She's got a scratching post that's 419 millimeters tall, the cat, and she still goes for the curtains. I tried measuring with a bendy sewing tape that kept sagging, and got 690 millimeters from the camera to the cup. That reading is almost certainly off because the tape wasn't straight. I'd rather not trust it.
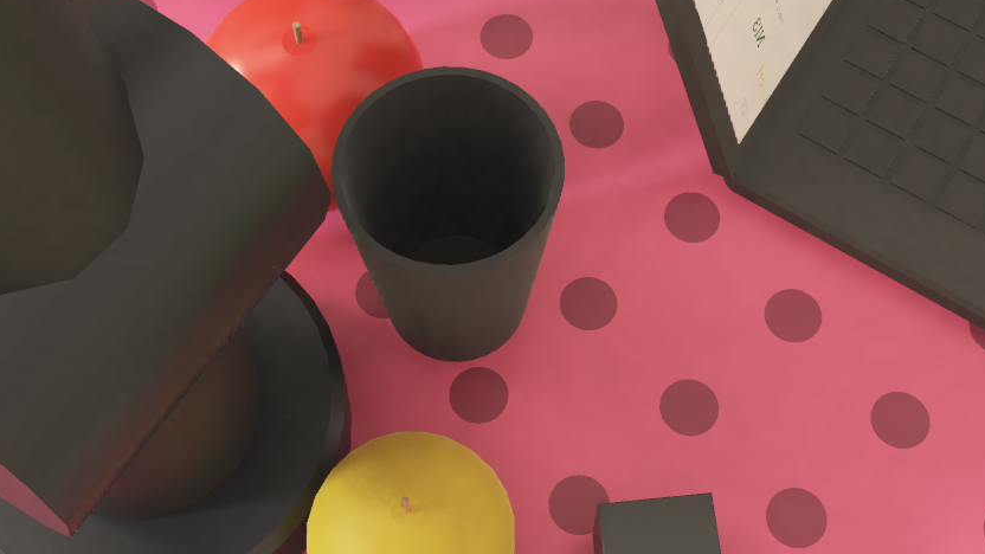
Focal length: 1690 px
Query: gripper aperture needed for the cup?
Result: ~69 millimeters
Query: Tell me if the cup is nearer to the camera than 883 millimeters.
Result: Yes
